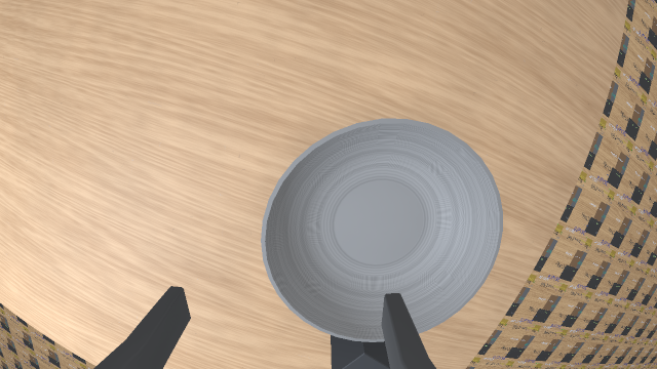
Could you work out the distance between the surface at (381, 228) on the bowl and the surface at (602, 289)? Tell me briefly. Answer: Around 1530 mm, point to point.
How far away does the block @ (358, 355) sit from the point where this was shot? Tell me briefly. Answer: Roughly 242 mm from the viewpoint.
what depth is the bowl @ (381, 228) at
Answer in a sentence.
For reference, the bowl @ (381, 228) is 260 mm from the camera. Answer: It's 260 mm.
